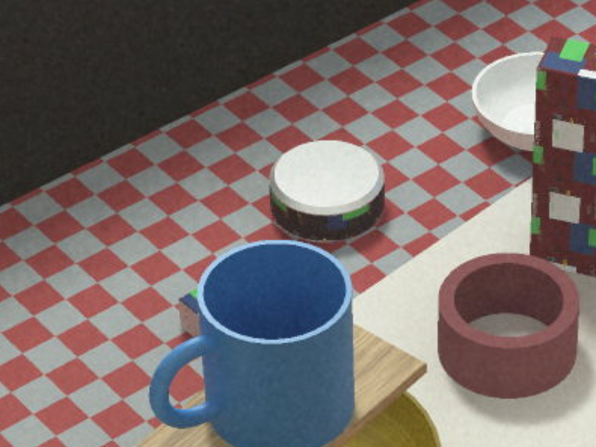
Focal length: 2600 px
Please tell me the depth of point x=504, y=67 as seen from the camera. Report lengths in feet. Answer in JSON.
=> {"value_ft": 6.6}
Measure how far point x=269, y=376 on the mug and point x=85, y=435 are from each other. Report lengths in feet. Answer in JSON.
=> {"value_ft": 1.6}
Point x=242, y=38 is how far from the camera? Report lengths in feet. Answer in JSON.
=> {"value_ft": 6.9}
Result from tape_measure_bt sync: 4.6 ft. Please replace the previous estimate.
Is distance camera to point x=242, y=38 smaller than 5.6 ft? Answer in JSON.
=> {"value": true}
